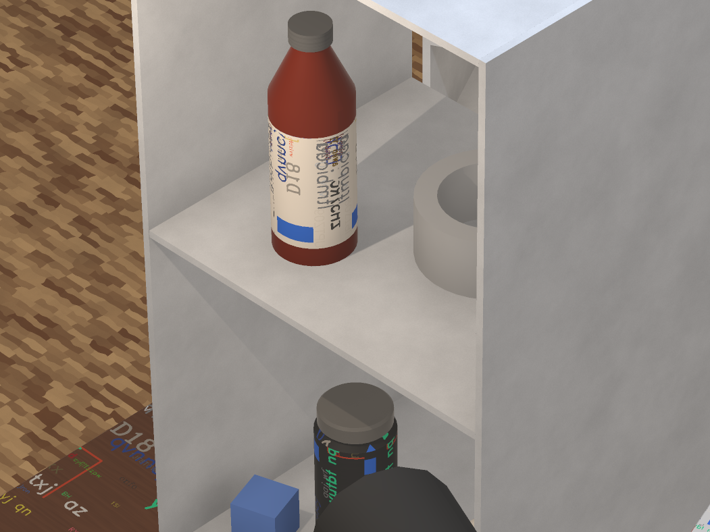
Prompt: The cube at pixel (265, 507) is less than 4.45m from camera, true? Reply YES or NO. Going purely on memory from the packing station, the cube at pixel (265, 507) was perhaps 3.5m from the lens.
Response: YES.

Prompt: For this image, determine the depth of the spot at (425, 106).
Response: 2.93m.

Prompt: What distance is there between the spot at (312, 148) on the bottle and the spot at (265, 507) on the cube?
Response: 0.36m.

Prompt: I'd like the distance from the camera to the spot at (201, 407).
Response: 2.95m.

